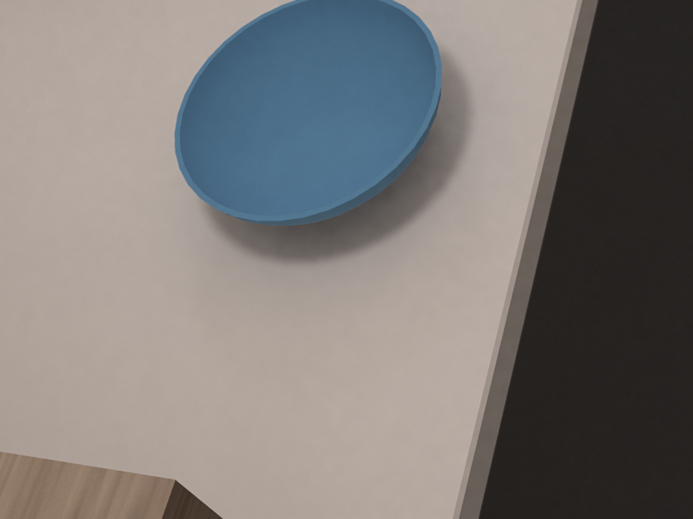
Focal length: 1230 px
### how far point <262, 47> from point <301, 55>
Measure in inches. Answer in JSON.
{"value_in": 0.8}

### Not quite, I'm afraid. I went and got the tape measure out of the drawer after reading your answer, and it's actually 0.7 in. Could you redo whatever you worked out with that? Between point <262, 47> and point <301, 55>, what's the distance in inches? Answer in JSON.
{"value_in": 0.7}

